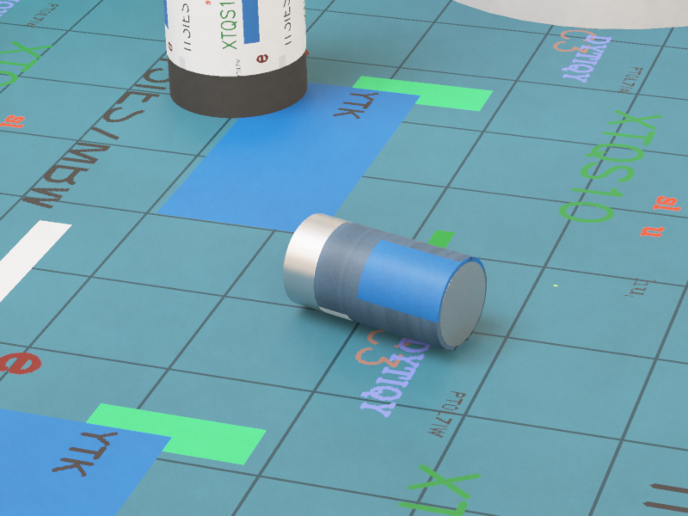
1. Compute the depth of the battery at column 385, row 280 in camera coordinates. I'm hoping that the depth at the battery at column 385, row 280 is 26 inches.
around 24.4 inches
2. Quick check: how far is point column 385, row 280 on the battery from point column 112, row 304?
around 3.3 inches
